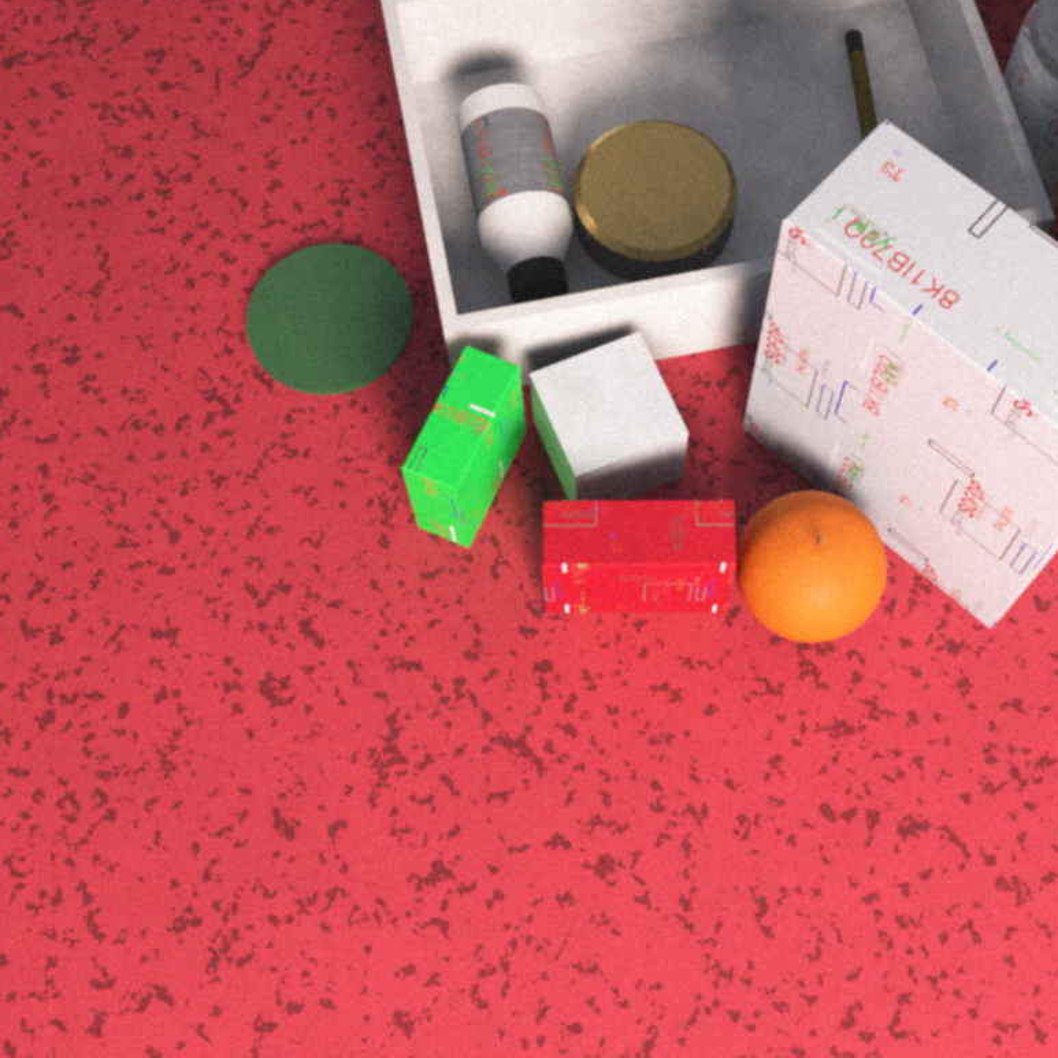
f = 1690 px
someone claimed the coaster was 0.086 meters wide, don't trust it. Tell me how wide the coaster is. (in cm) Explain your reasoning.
Depth ≈ 87.6 cm
Edges: (247, 319), (412, 319)
Span in pixels = 412 - 247 = 165 px
Physical span = depth · span in pixels / focal length = 87.6 · 165 / 1690 = 8.6 cm
